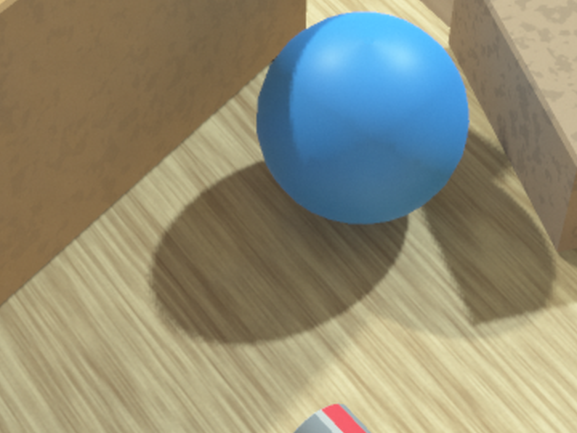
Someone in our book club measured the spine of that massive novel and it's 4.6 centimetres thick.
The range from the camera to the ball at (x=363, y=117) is 28.1 centimetres.
